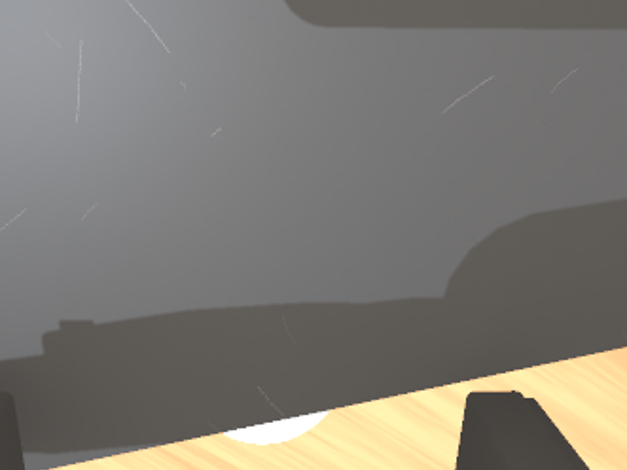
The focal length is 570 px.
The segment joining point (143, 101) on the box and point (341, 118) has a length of 2.4cm.
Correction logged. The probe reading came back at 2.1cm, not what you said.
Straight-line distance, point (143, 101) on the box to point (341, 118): 2.1cm.
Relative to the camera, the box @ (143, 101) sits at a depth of 5.7cm.
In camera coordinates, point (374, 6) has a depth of 5.5cm.
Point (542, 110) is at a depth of 6.1cm.
